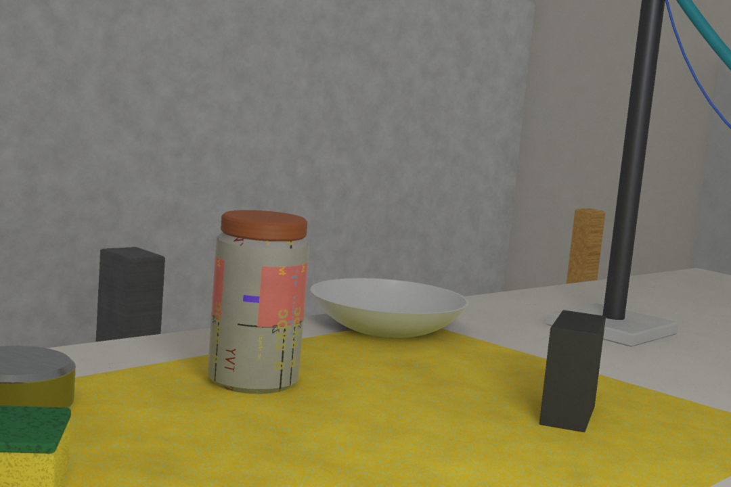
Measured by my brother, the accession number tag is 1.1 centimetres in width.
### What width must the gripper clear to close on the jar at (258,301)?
7.3 centimetres

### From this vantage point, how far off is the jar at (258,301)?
86.1 centimetres

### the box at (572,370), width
4.2 centimetres

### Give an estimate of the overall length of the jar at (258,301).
14.8 centimetres

